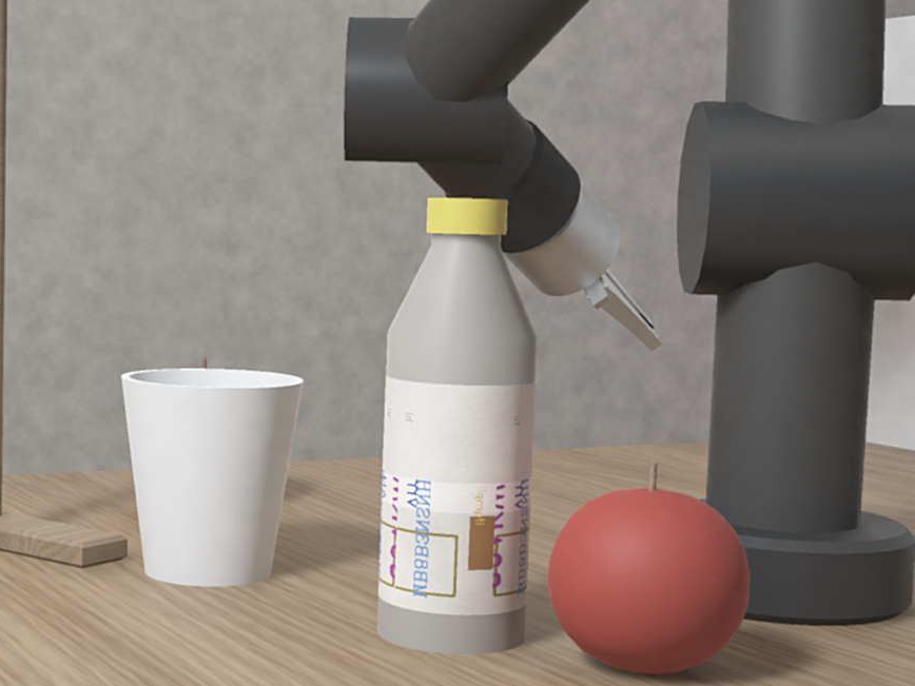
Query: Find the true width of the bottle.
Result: 56 mm
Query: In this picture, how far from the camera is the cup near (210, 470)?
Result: 713 mm
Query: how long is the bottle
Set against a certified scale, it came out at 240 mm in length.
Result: 240 mm
